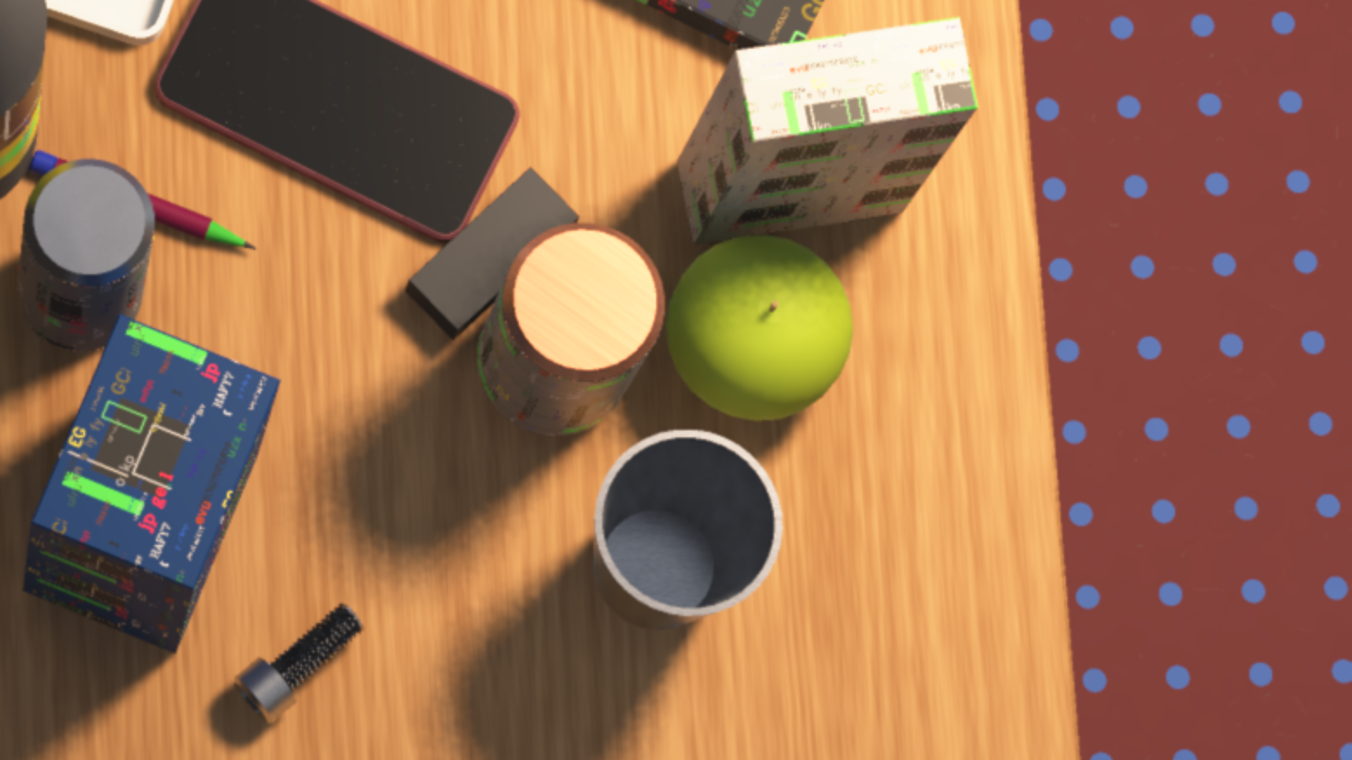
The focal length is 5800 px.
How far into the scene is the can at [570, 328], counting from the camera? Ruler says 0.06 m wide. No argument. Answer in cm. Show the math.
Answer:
True size = 6.0 cm (given)
Edges: (499, 294), (640, 364)
Apparent size = √((640 − 499)² + (364 − 294)²) = 157 px
Depth = focal length × true size / apparent size = 5800 × 6.0 / 157 = 221.7 cm
